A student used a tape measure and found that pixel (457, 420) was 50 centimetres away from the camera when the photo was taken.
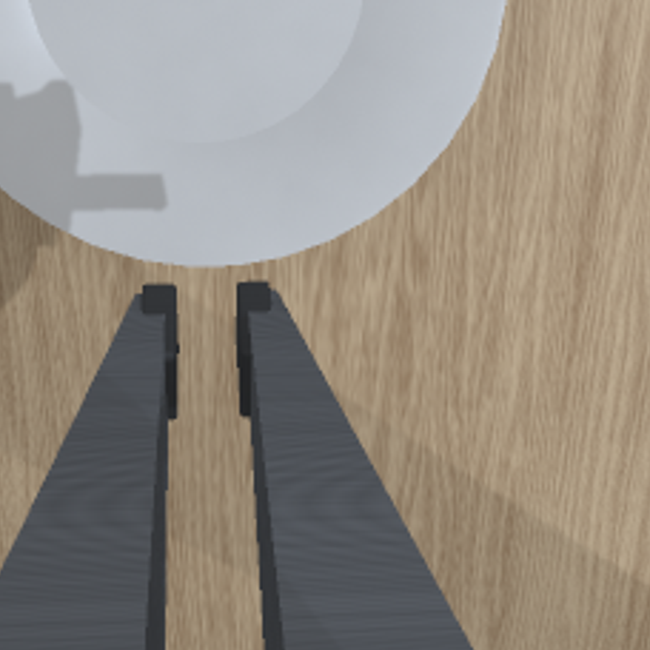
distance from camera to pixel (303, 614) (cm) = 13
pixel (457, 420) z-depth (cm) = 50
